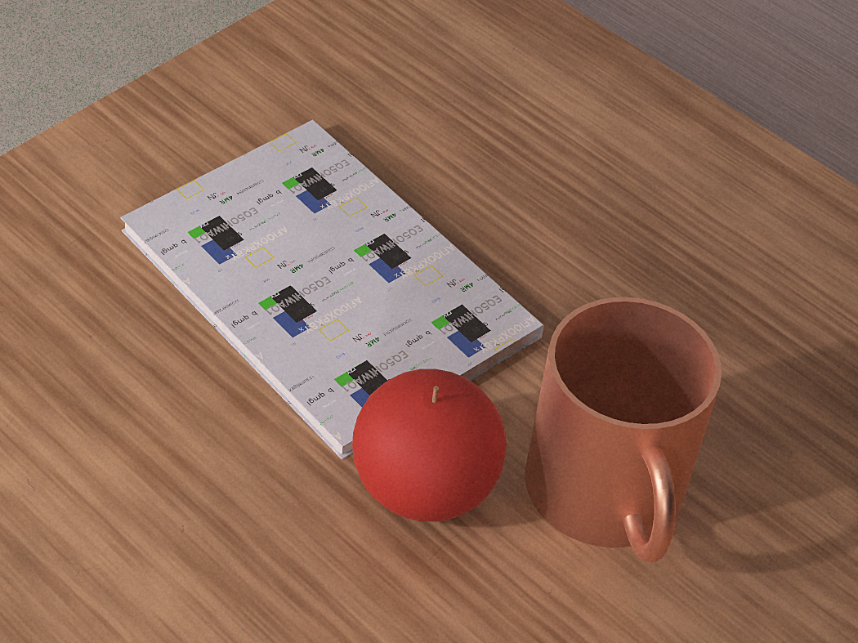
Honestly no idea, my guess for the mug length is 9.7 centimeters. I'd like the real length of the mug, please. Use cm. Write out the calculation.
Depth: about 90.2 cm
Edge pixels: (579, 541), (654, 301)
Span in pixels = sqrt((654 - 579)^2 + (541 - 301)^2) = 251 px
Focal length: about 1770 px
Real span = depth * span in pixels / focal length = 90.2 * 251 / 1770 = 12.8 cm
